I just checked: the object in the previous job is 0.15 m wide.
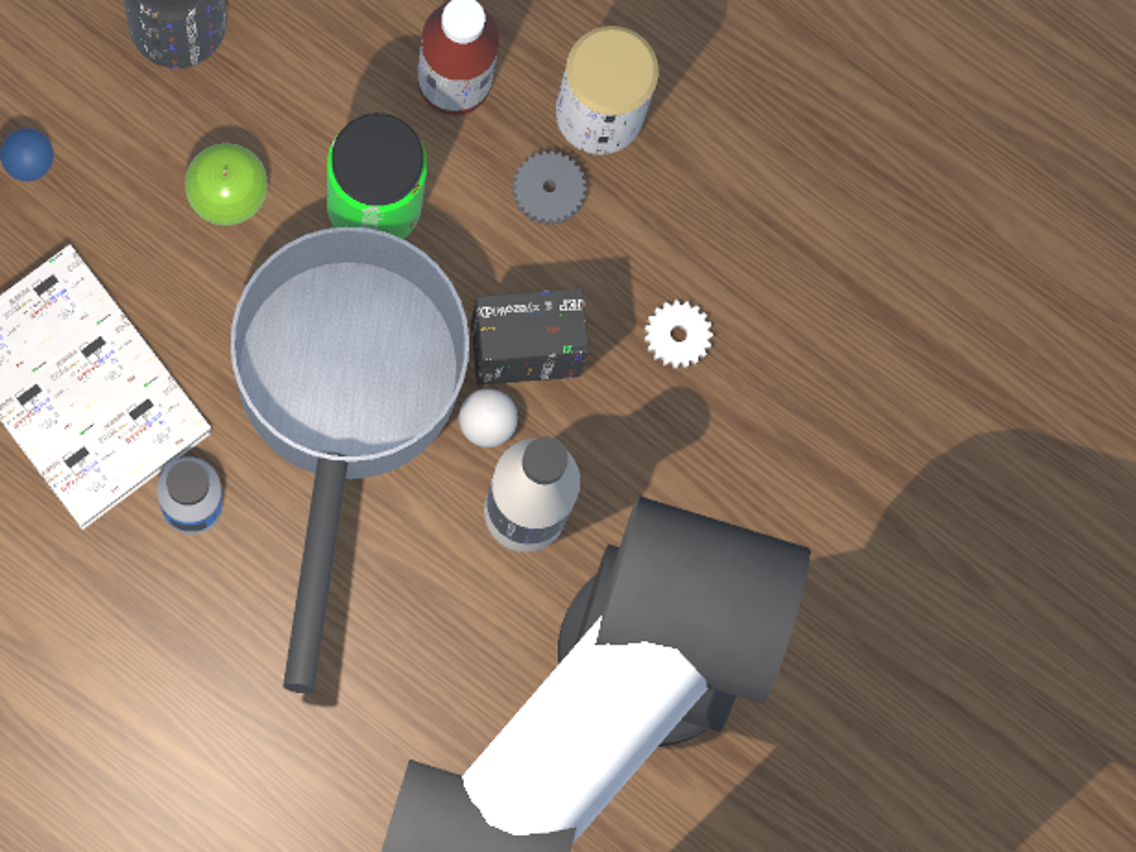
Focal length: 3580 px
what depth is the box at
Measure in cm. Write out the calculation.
True size: about 8.0 cm
Edges: (474, 341), (586, 331)
Apparent size = sqrt((586 - 474)^2 + (341 - 331)^2) = 112 px
Distance = focal length * true size / apparent size = 3580 * 8.0 / 112 = 255.7 cm
